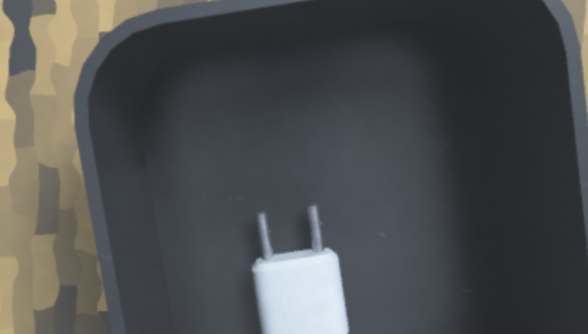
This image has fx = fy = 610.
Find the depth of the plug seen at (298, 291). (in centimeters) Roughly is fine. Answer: about 22 centimeters
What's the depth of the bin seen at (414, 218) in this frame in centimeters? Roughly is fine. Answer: about 23 centimeters
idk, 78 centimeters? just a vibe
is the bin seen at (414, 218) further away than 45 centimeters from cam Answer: no
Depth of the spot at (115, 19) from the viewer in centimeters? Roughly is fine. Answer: about 23 centimeters
